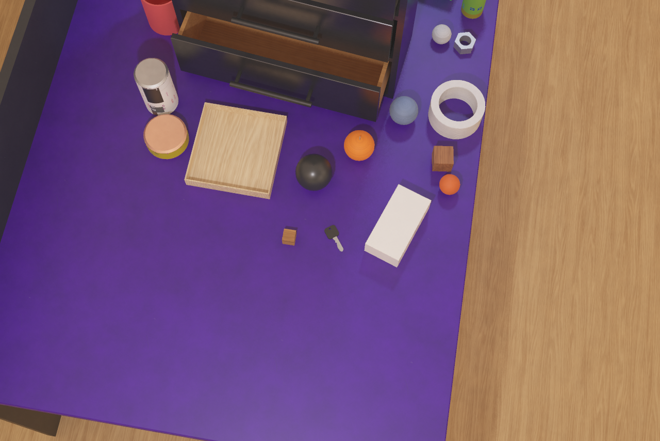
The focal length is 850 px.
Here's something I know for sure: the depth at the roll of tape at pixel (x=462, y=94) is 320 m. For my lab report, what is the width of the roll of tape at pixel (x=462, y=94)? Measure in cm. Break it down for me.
320 m can't be right, so I'll go by the picture.
Distance from the camera ≈ 166.2 cm
Edge pixels: (430, 101), (481, 118)
Span in the image = √((481 - 430)² + (118 - 101)²) = 54 px
True span = distance from the camera × span in the image / focal length = 166.2 × 54 / 850 = 10.6 cm
